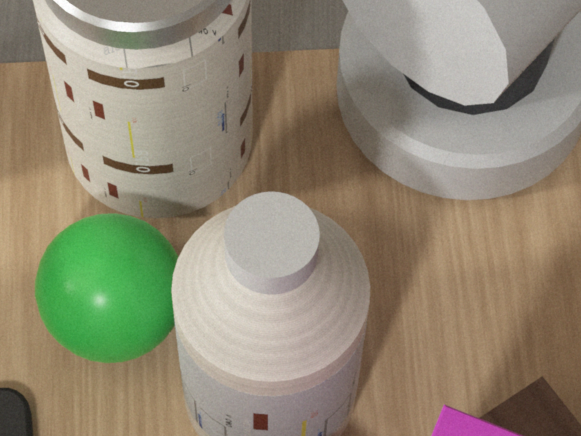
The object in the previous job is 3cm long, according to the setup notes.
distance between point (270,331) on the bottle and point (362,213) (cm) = 15
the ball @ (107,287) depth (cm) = 60
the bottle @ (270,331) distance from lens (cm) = 53
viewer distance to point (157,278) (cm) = 61
